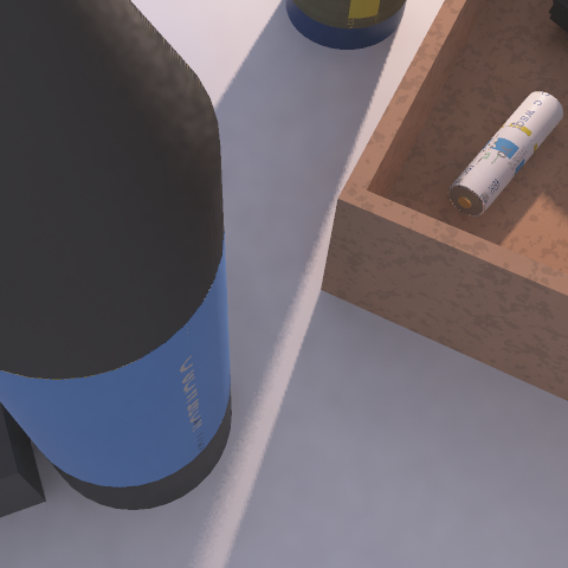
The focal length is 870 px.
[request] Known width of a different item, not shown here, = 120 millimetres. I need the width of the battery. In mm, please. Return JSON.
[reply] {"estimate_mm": 17}
